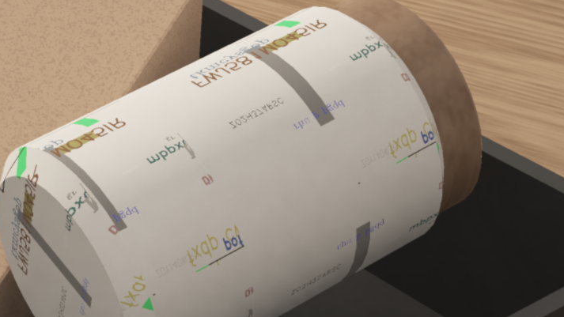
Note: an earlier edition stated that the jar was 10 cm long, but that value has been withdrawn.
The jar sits 61.8 cm from the camera.
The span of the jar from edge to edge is 7.4 cm.
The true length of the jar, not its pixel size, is 14.1 cm.
